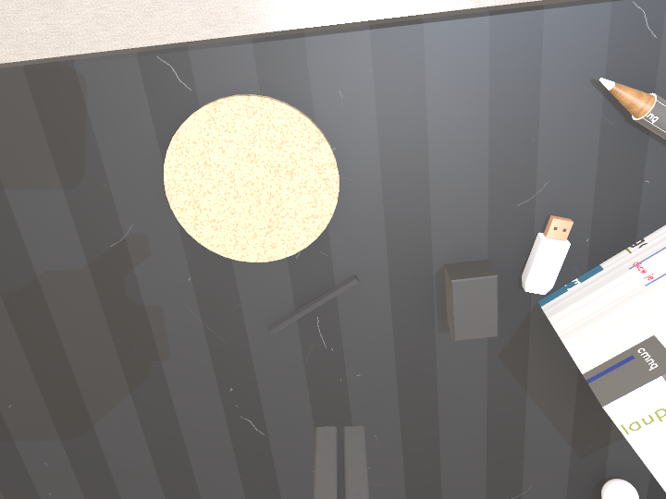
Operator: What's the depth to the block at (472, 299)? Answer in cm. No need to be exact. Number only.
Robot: 33
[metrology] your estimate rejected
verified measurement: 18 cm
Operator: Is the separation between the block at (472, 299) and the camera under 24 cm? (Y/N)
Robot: Y
